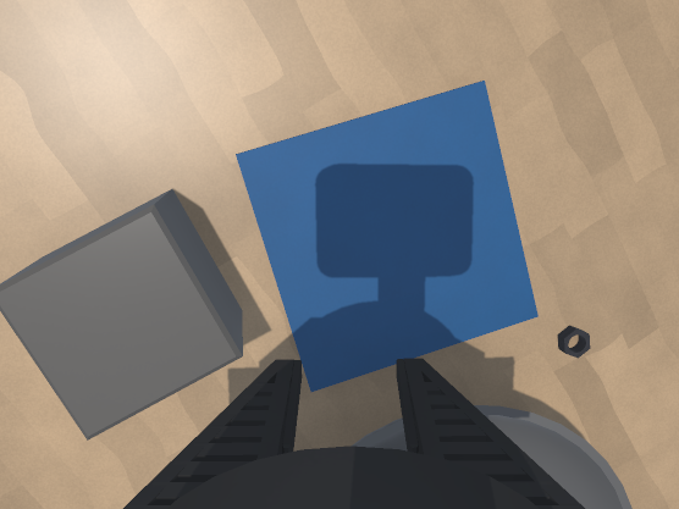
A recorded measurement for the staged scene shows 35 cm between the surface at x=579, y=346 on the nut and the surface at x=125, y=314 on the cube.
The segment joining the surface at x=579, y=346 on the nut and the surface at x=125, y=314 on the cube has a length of 35 cm.
